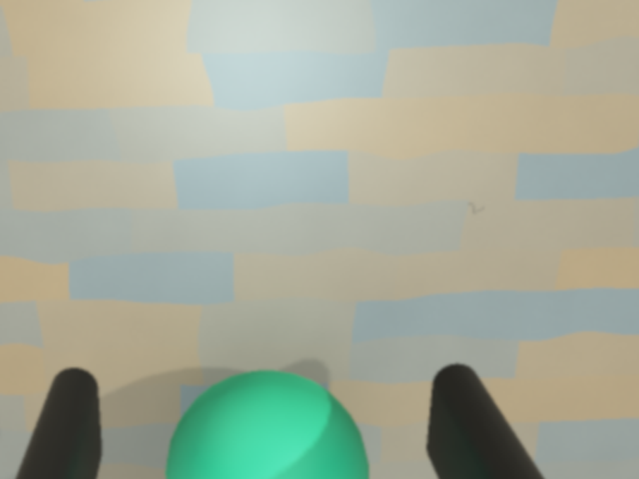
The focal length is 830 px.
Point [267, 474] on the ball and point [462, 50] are 92 mm apart.
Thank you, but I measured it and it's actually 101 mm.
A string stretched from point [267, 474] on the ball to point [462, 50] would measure 101 mm.
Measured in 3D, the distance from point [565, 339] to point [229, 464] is 93 mm.
